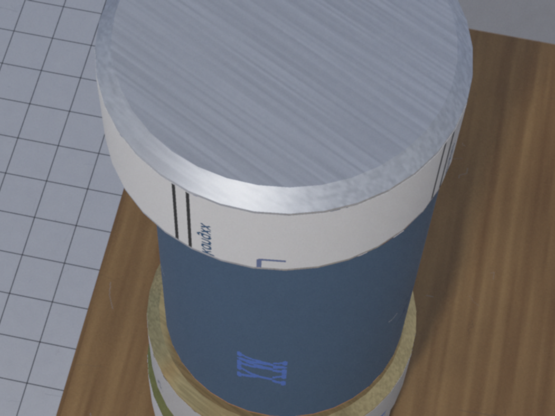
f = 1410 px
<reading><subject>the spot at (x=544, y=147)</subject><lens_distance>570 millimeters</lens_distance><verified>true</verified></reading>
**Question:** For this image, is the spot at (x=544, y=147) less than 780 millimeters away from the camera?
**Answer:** Yes

